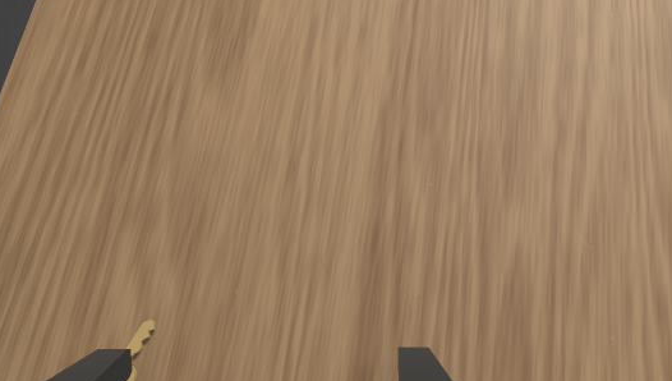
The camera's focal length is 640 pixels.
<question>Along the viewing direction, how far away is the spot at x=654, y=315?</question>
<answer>approx. 29.2cm</answer>
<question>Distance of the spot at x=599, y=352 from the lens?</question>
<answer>approx. 28.9cm</answer>
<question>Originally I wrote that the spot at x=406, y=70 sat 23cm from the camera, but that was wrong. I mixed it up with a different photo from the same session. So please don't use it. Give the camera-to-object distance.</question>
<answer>approx. 35.3cm</answer>
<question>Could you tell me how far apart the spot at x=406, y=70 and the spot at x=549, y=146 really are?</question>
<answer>approx. 8.8cm</answer>
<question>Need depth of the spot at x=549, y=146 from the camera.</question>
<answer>approx. 32.7cm</answer>
